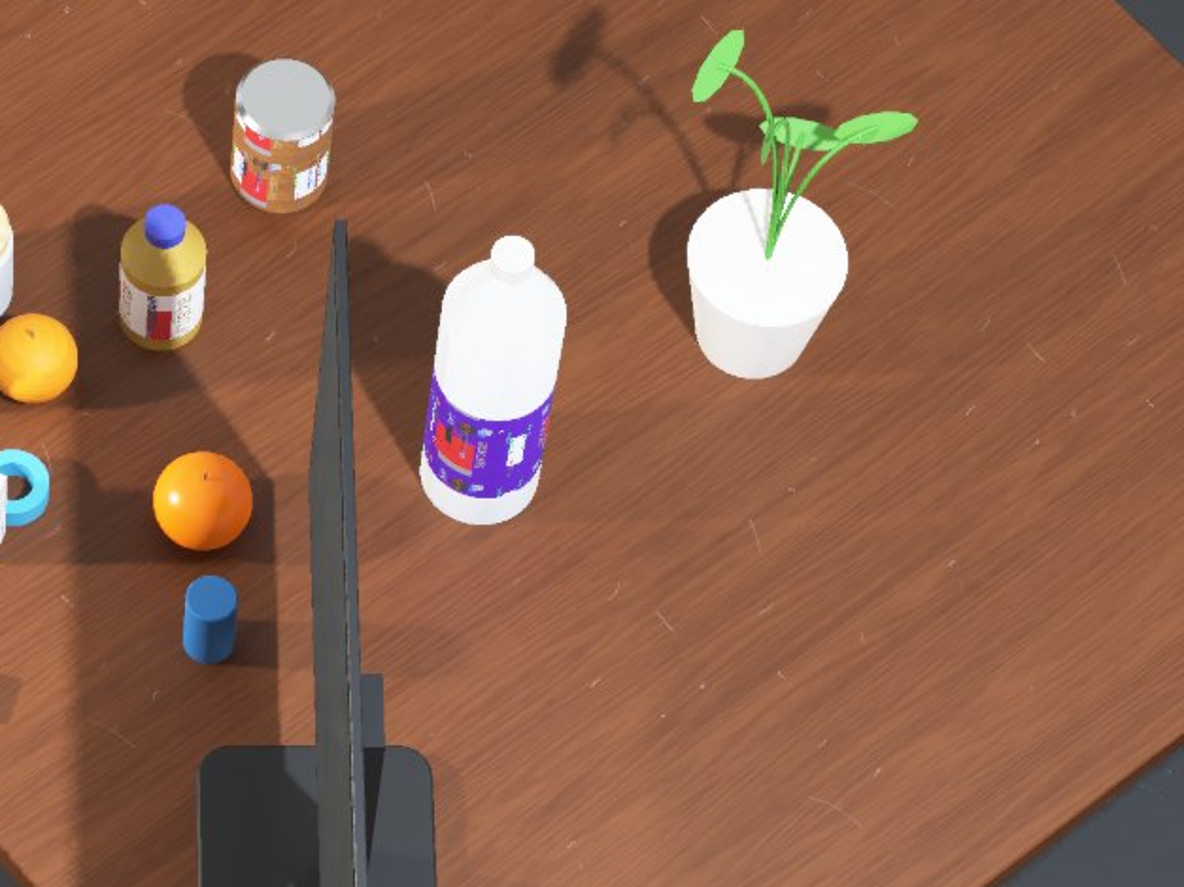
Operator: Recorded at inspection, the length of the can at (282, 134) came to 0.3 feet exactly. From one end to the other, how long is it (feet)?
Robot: 0.3
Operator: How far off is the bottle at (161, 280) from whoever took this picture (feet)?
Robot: 10.5
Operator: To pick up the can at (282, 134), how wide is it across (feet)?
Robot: 0.2
